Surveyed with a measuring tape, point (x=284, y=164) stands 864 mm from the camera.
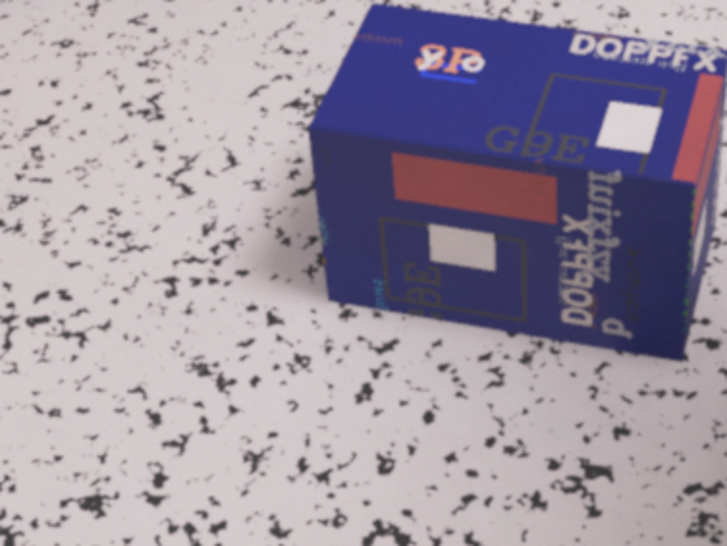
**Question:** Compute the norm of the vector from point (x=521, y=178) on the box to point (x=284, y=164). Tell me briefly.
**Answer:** 187 mm

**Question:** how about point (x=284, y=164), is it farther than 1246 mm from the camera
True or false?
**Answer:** false

